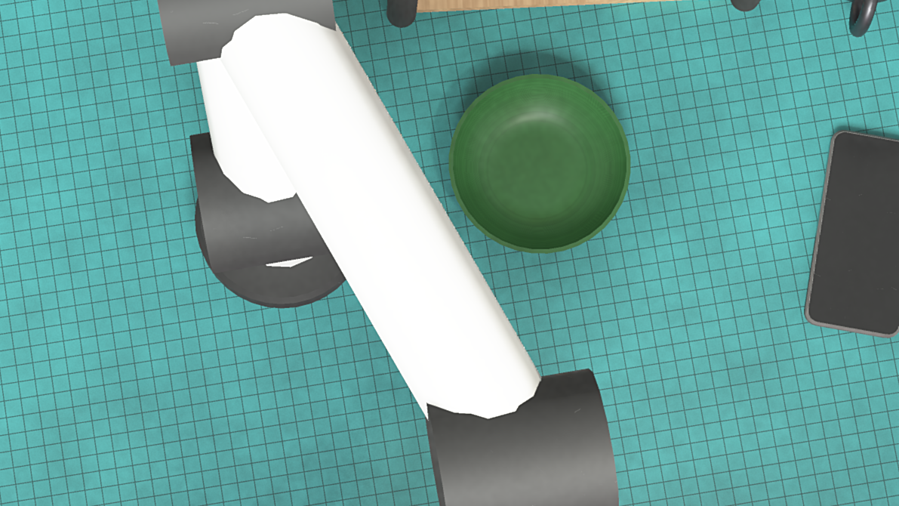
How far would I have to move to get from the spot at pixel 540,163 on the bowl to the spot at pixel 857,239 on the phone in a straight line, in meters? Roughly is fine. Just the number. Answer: 0.2
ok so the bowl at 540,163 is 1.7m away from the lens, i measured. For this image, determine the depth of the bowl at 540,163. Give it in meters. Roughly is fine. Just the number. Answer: 1.7
